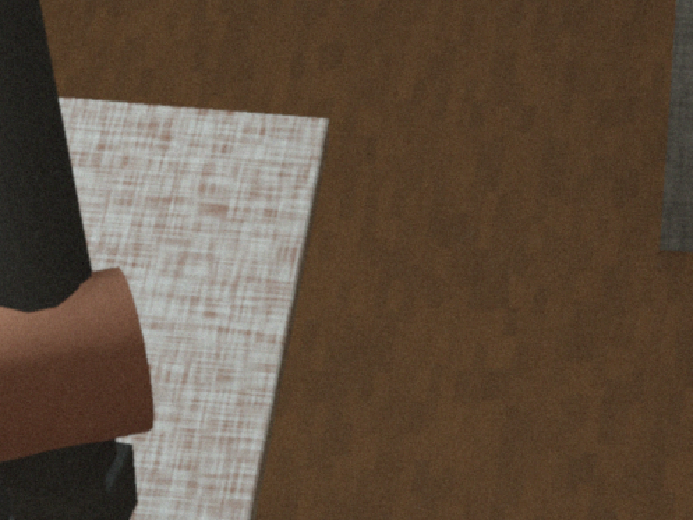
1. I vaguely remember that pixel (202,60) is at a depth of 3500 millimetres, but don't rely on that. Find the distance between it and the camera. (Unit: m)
4.48
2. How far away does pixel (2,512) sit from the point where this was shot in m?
2.81
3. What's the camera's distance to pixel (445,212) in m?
4.3
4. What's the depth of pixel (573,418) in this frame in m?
4.07
